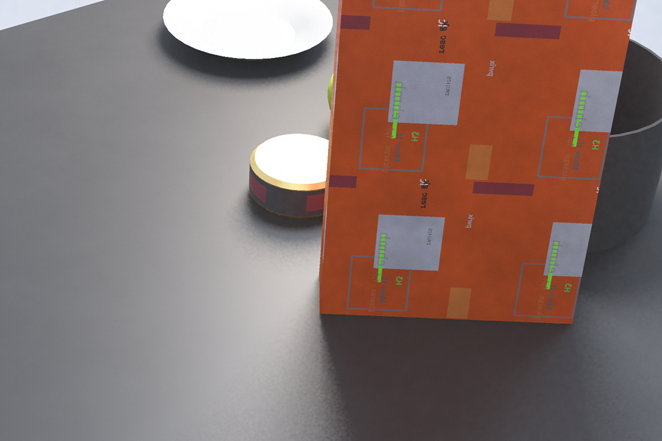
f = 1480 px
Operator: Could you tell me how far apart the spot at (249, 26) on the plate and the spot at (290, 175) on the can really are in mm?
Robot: Somewhere around 320mm.
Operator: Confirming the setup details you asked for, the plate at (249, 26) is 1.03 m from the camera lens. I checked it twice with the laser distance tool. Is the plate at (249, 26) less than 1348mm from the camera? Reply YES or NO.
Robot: YES.
